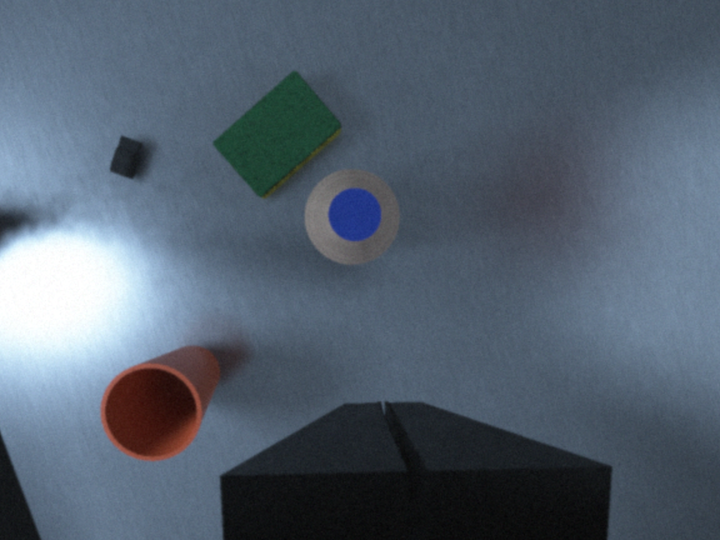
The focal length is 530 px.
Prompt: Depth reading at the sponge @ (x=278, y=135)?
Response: The depth is 410 mm.

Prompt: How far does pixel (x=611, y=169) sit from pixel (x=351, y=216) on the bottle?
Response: Looks like 270 mm.

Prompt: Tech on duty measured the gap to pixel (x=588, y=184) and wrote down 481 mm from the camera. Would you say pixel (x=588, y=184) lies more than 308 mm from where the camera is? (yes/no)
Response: Yes.

